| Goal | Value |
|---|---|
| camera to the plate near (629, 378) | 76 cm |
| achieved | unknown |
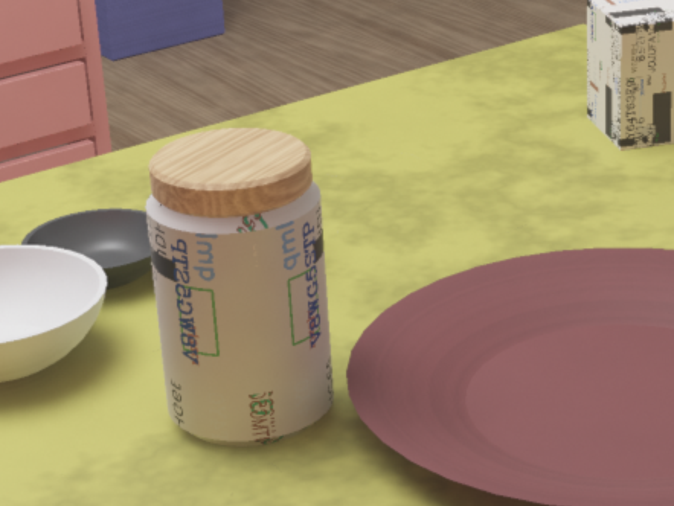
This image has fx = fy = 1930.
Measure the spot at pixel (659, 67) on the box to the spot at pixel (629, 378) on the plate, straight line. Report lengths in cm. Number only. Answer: 30.2
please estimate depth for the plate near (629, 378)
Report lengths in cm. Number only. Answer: 86.4
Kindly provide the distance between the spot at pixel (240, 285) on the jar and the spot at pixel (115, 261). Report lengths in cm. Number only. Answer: 22.9
